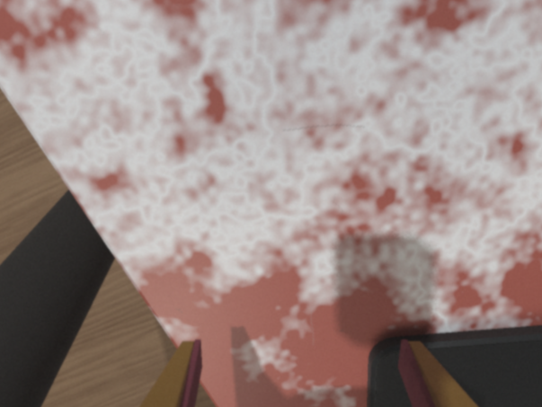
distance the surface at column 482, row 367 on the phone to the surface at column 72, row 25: 0.193m.
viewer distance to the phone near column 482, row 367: 0.195m.
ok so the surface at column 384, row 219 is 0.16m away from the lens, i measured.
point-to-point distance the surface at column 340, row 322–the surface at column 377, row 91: 0.083m.
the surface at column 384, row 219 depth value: 0.16m.
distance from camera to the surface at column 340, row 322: 0.176m.
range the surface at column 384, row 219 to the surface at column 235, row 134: 0.056m.
